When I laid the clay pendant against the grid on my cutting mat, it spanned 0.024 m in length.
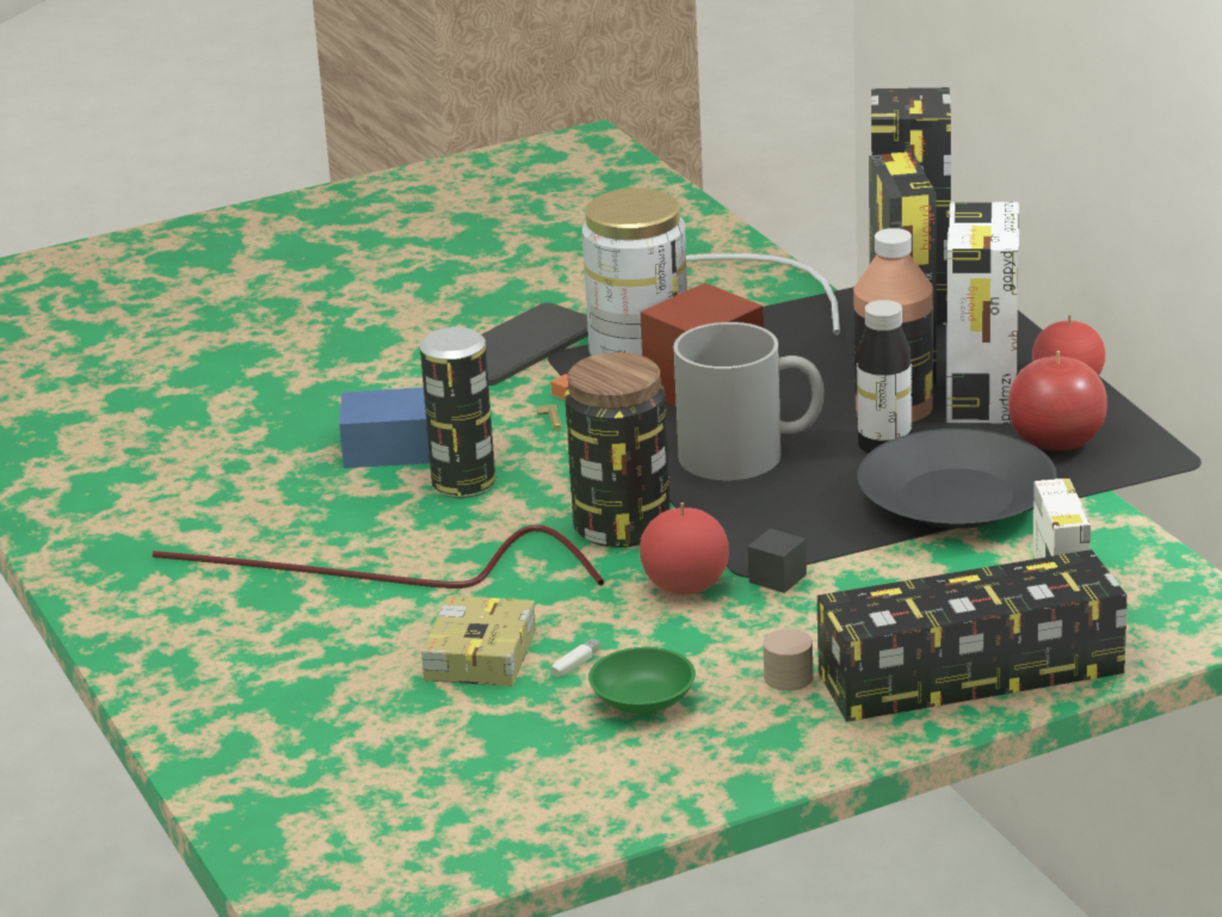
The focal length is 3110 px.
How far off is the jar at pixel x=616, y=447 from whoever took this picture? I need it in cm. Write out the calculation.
Real size: about 15.3 cm
Edge pixels: (612, 352), (624, 545)
Size in the image = sqrt((624 - 612)^2 + (545 - 352)^2) = 193 px
Distance = focal length * real size / size in the image = 3110 * 15.3 / 193 = 246.5 cm
